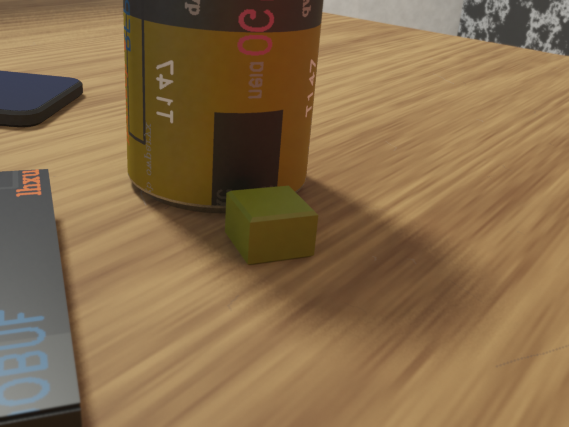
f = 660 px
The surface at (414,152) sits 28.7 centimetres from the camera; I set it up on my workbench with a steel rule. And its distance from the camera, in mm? 287 mm.
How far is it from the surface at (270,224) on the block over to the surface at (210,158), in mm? 35 mm.
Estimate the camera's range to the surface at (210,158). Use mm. 204 mm.
